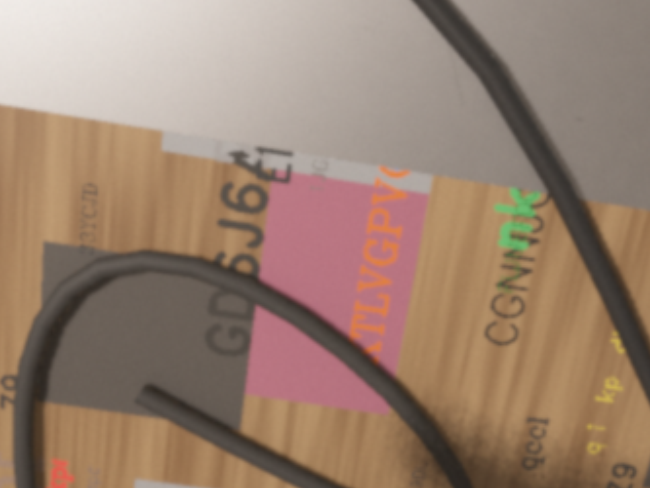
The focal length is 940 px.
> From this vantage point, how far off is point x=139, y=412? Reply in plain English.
The distance from the camera to point x=139, y=412 is 10 in.
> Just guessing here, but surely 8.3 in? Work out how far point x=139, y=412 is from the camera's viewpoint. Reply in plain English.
Along the camera's viewing axis, point x=139, y=412 is 10 in out.
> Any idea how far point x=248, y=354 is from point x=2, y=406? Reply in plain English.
The Euclidean distance from point x=248, y=354 to point x=2, y=406 measures 2.7 in.
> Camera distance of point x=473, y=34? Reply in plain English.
Seen from the camera, point x=473, y=34 lies at a depth of 8.4 in.
